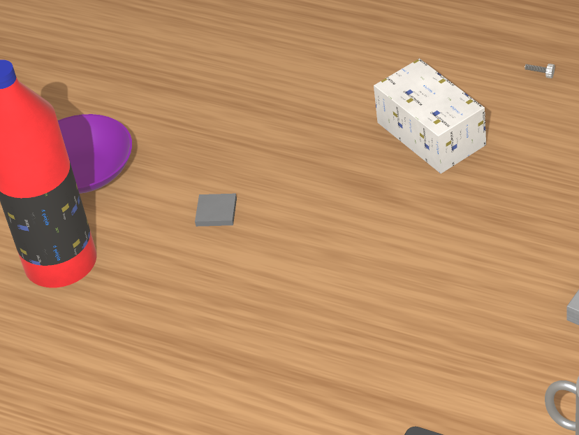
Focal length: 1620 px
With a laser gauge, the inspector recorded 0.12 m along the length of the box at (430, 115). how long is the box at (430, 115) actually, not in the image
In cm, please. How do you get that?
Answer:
Physical size = 12.0 cm (from the question)
So the length is 12.0 cm.
